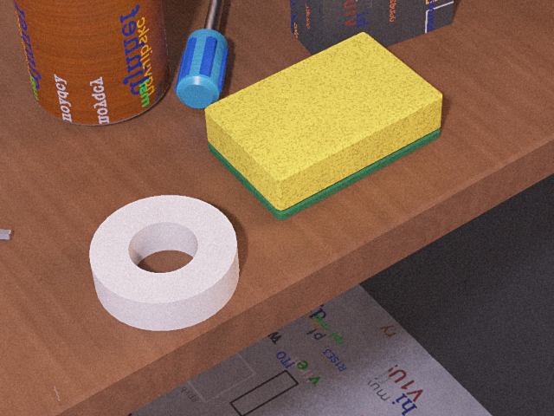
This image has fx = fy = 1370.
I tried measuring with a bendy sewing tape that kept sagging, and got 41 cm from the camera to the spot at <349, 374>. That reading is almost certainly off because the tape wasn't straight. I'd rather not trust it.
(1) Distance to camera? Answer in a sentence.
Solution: Relative to the camera, the spot at <349, 374> sits at a depth of 158.5 cm.
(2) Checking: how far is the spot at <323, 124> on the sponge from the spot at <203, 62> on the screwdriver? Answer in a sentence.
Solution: The straight-line distance between the spot at <323, 124> on the sponge and the spot at <203, 62> on the screwdriver is 8.3 cm.
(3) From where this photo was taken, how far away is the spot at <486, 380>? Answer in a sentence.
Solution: The spot at <486, 380> has a depth from the camera of 151.1 cm.
